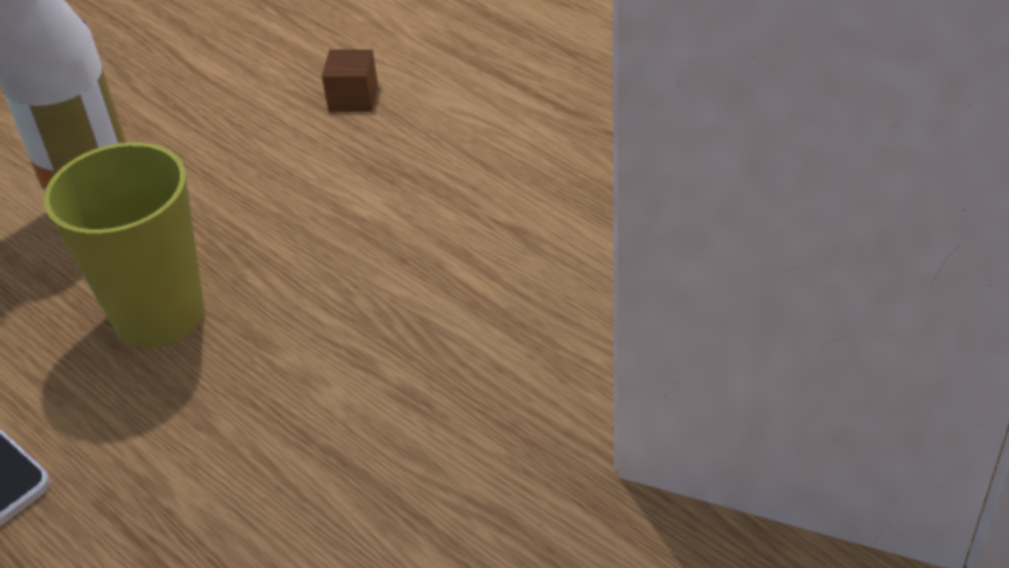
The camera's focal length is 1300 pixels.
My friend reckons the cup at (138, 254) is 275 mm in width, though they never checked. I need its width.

I'd say 69 mm.

